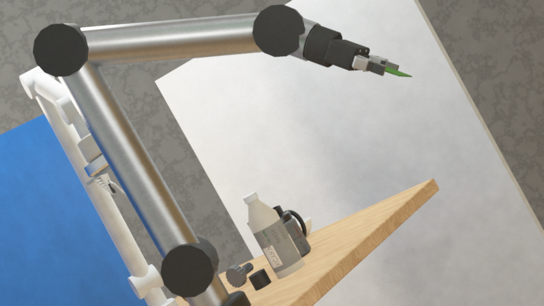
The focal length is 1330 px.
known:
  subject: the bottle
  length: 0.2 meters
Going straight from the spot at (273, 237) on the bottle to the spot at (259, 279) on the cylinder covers 0.1 meters.
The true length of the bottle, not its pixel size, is 0.2 meters.
